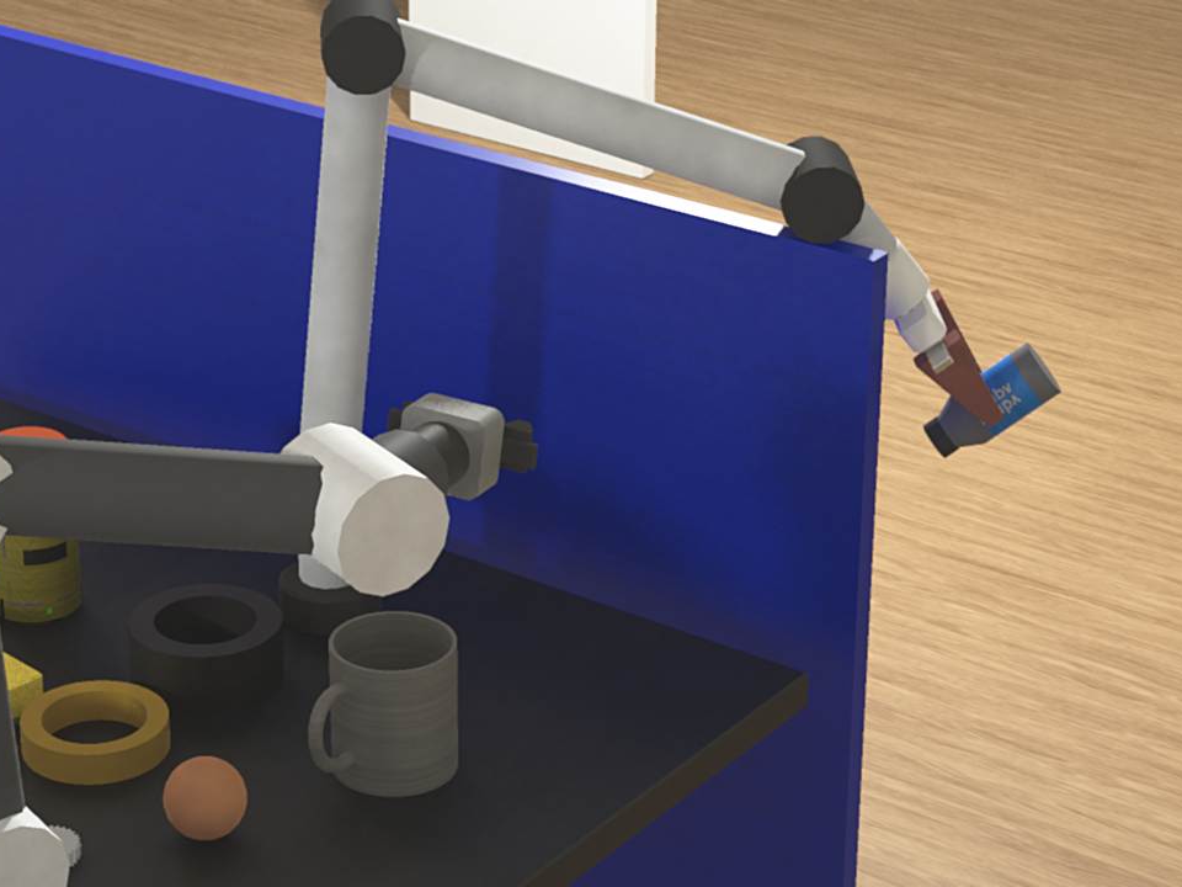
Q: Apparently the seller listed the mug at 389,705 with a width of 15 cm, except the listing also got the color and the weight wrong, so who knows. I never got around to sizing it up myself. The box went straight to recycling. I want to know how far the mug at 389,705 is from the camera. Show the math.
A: Real size ≈ 10.2 cm
Endpoints: (315, 704), (457, 704)
Size in the image = 457 - 315 = 142 px
Focal length ≈ 3390 px
Depth = focal length * real size / size in the image = 3390 * 10.2 / 142 = 243.5 cm
